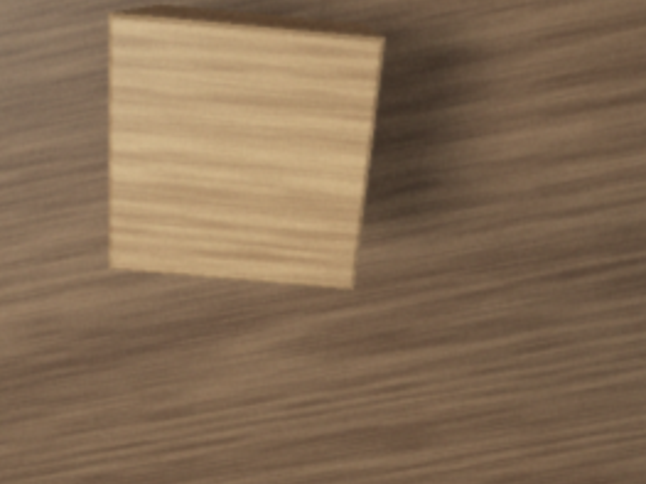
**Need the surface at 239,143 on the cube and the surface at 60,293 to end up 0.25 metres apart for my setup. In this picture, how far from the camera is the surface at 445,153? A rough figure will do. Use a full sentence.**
The camera is separated from the surface at 445,153 by 0.22 metres.

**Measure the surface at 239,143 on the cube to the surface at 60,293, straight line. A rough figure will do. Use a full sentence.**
A straight line from the surface at 239,143 on the cube to the surface at 60,293 would be 0.11 metres long.

